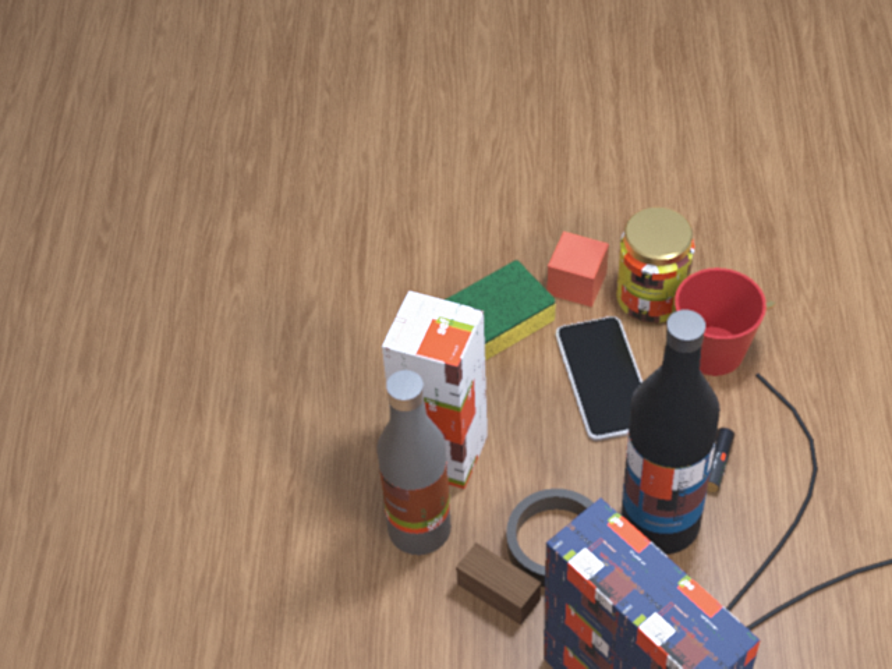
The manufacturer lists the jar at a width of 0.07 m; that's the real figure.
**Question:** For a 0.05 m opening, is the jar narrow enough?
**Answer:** No

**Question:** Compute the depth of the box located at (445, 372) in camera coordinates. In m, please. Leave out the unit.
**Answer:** 1.35

